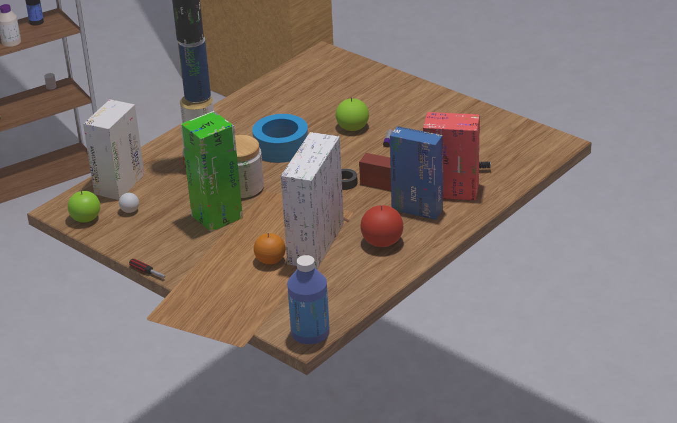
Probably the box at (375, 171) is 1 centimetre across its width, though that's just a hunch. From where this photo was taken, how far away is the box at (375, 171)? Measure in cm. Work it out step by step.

Physical span ≈ 6.4 cm
Opposite edges: (359, 171), (390, 171)
Apparent span = 390 - 359 = 31 px
Focal length ≈ 1510 px
Distance from the camera = focal length · physical span / apparent span = 1510 · 6.4 / 31 = 311.7 cm
